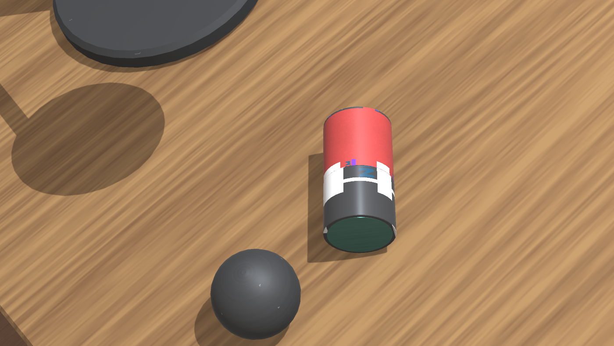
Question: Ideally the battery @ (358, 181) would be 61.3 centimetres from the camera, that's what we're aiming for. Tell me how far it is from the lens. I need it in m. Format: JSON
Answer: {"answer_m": 0.458}

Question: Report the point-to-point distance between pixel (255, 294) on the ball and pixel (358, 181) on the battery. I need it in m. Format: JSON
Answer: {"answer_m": 0.07}

